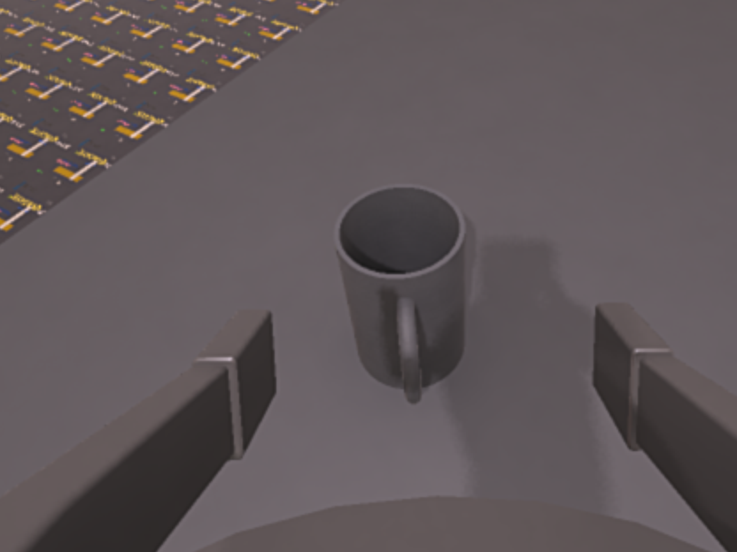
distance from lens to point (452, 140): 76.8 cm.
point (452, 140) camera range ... 76.8 cm
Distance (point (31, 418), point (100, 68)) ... 270.9 cm
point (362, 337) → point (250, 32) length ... 281.5 cm
